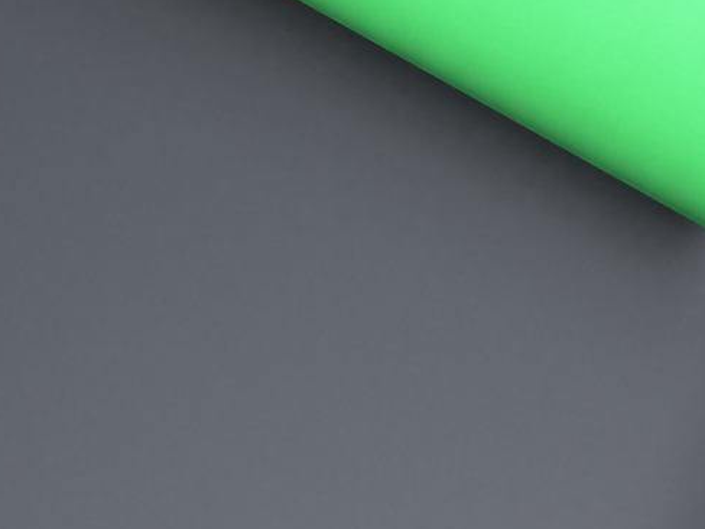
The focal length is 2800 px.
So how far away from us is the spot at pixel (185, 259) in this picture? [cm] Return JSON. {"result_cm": 40}
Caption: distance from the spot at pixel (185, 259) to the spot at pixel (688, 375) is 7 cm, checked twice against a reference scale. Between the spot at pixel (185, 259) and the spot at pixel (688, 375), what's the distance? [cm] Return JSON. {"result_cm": 7}
